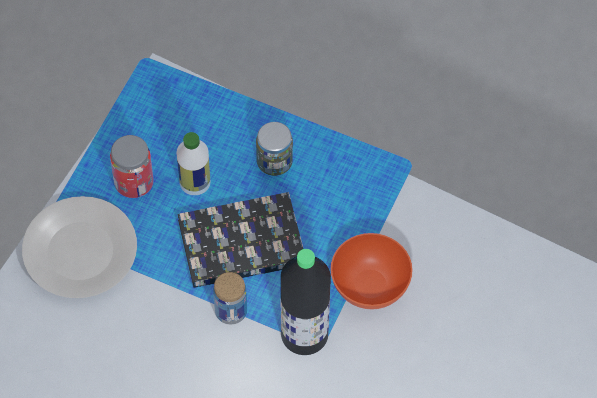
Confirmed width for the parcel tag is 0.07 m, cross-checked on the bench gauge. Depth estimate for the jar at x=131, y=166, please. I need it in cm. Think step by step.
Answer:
Actual size ≈ 7.4 cm
Opposite edges: (112, 169), (151, 163)
Size in the image = √((151 − 112)² + (169 − 163)²) = 39 px
Focal length ≈ 1930 px
Distance = focal length × actual size / size in the image = 1930 × 7.4 / 39 = 366.2 cm
